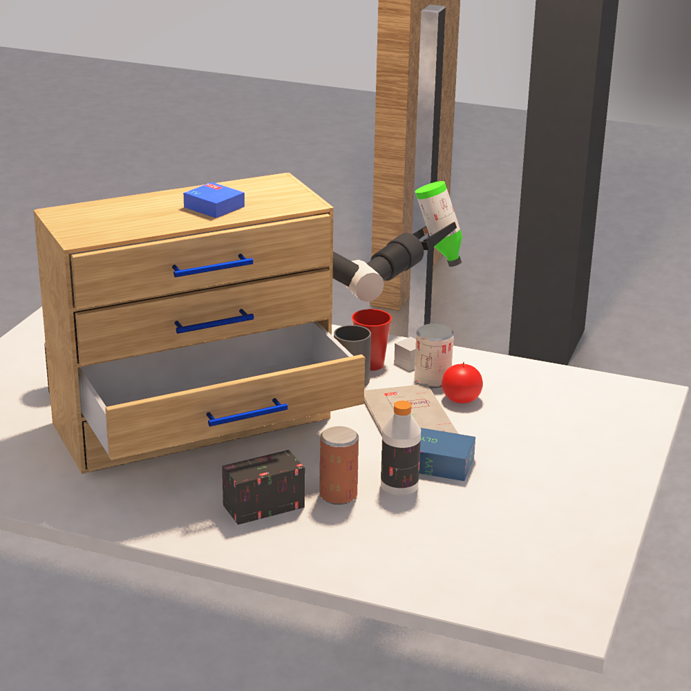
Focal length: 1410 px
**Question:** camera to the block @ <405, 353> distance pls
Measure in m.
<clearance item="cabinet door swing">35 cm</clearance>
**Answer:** 2.86 m.

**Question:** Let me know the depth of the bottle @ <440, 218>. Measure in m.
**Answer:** 3.06 m.

